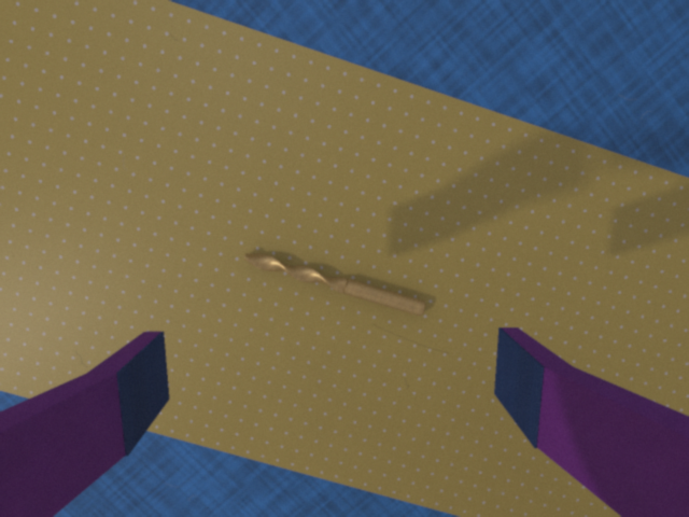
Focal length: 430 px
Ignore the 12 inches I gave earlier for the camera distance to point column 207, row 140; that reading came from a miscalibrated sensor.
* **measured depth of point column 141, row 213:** 8.9 inches
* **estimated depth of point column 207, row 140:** 8.7 inches
